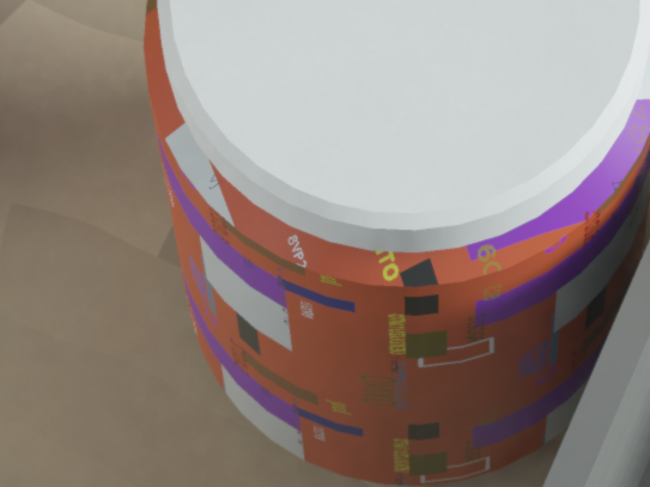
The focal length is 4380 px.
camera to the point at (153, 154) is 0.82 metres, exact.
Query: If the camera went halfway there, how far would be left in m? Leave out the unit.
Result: 0.41
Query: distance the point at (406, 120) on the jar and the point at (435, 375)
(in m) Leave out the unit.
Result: 0.072
